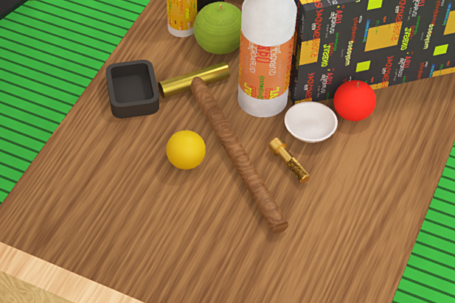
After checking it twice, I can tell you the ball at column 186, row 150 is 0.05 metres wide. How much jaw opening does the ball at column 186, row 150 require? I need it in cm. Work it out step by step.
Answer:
Physical span = 5.0 cm (your figure)
There's nothing to calculate: the width is 5.0 cm.
